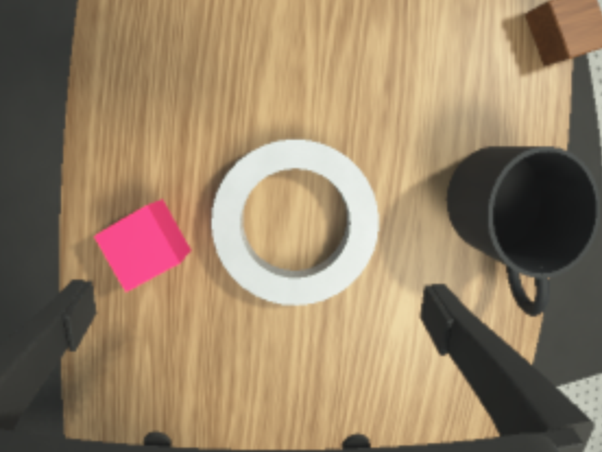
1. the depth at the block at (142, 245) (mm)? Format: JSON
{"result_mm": 341}
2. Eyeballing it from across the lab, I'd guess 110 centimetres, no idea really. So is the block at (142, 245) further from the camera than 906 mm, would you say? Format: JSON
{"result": false}
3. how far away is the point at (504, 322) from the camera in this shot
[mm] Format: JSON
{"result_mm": 401}
